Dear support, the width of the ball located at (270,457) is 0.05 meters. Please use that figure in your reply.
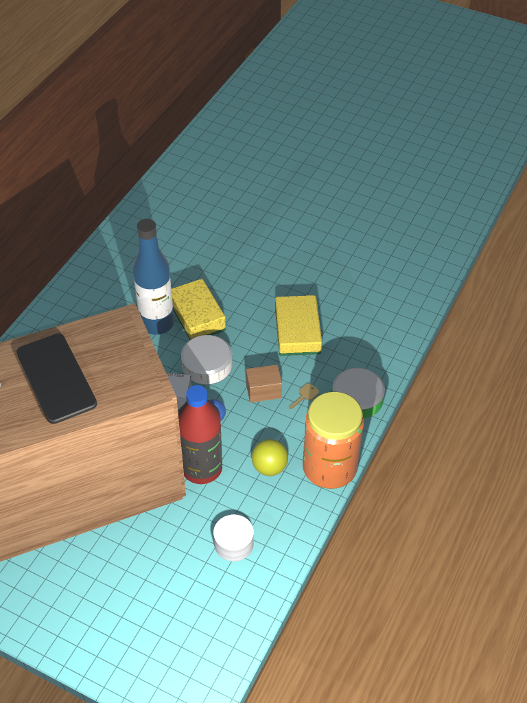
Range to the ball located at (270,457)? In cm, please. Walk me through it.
True size = 5.0 cm (as stated)
Opposite edges: (252, 457), (287, 457)
Size in the image = 287 - 252 = 35 px
Focal length: about 1020 px
Distance from the camera = focal length * true size / size in the image = 1020 * 5.0 / 35 = 145.7 cm
